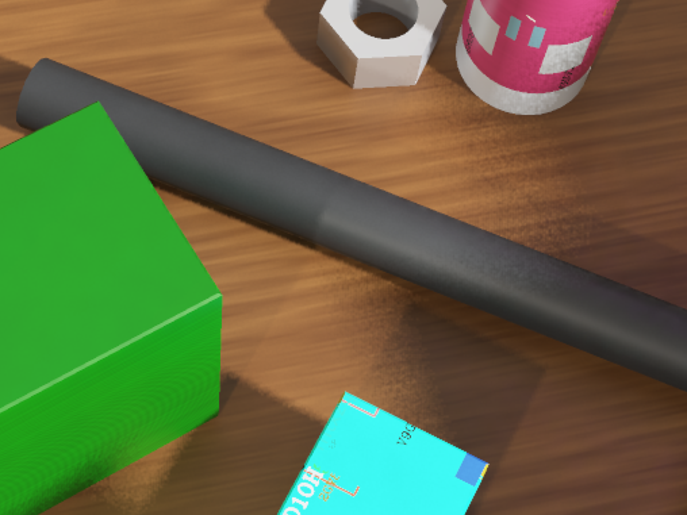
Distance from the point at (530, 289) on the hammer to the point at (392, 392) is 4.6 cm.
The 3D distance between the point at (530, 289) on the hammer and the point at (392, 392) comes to 4.6 cm.
